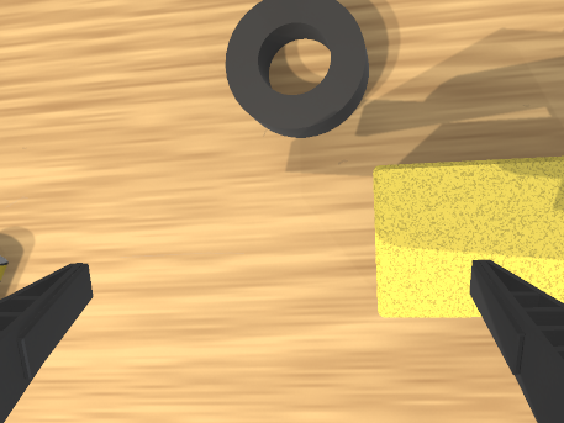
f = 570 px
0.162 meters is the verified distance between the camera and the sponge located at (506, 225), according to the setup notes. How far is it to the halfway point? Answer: Going by the figure you gave, it's 0.081 meters.
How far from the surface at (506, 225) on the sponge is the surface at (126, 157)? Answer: It comes to 0.143 meters.
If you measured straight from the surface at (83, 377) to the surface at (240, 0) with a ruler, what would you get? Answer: It comes to 0.156 meters.
